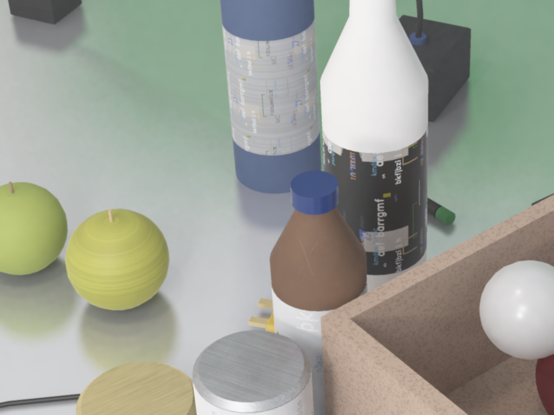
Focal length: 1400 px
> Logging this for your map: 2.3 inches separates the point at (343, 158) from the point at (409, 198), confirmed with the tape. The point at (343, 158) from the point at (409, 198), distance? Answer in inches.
2.3 inches
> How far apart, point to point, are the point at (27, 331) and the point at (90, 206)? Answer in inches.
6.3 inches
